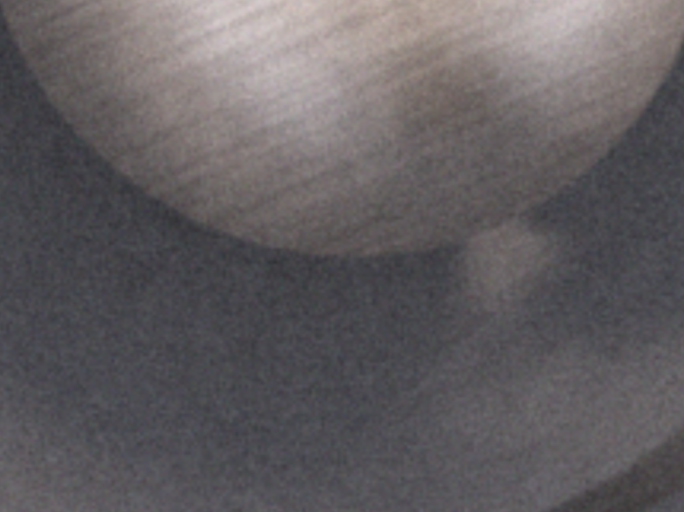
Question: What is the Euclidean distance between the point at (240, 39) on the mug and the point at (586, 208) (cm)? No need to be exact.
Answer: ~4 cm

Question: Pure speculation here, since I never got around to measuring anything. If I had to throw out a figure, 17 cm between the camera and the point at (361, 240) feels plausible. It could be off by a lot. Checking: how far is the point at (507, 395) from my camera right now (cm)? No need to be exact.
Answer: ~10 cm

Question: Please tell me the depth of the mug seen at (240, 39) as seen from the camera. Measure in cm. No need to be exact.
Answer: ~16 cm

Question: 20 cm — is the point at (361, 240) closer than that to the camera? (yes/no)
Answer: yes

